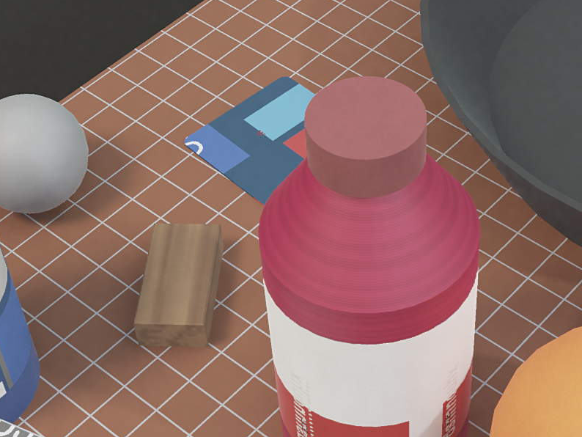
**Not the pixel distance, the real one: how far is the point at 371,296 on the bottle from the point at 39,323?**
0.163 m

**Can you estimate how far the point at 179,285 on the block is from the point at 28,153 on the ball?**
0.071 m

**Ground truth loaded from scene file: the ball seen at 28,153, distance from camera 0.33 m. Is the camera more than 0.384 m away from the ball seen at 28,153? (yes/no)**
no

